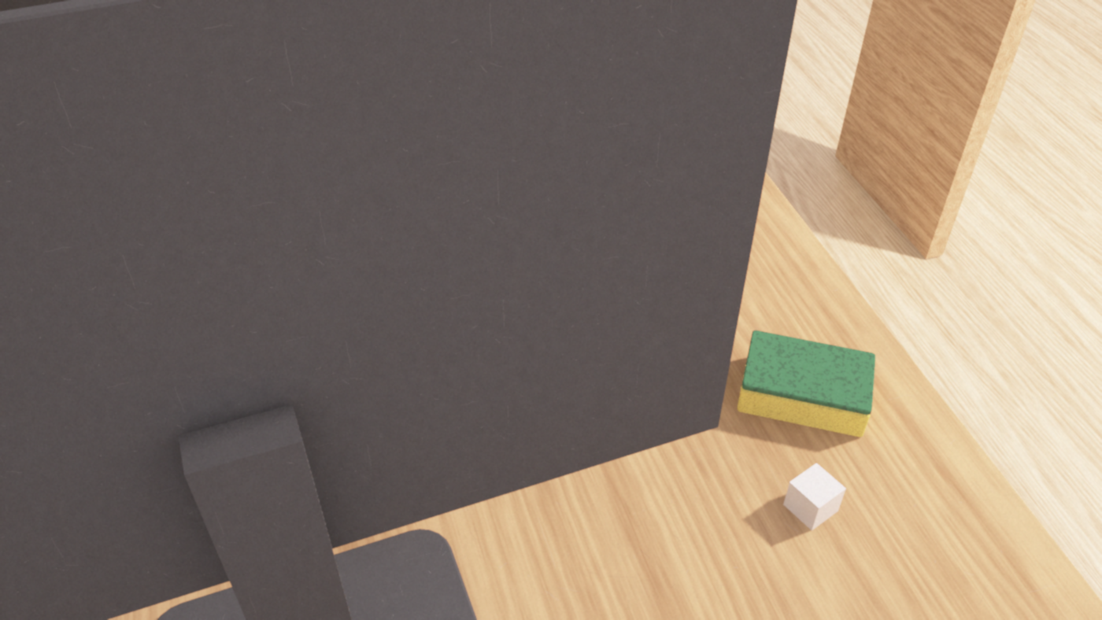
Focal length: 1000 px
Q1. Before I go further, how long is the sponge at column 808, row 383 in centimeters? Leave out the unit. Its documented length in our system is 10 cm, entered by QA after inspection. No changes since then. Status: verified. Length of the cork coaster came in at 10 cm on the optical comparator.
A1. 10

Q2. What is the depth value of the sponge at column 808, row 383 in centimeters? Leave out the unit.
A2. 79.2

